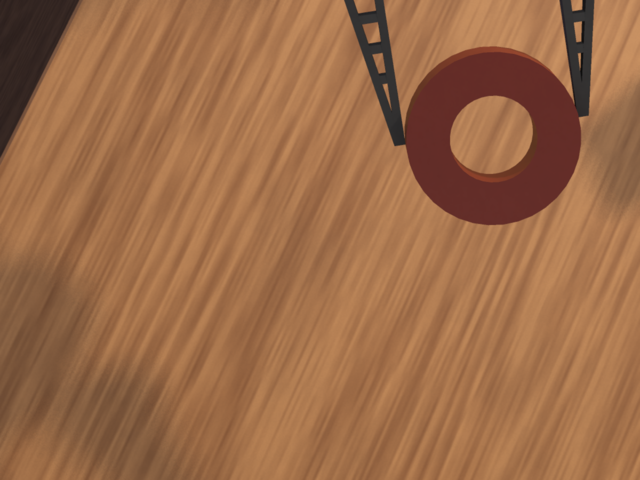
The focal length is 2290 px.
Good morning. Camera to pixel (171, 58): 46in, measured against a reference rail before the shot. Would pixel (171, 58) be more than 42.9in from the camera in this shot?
Yes
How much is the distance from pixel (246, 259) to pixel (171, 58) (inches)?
~4.4in
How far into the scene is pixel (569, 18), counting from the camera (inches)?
~36.8in
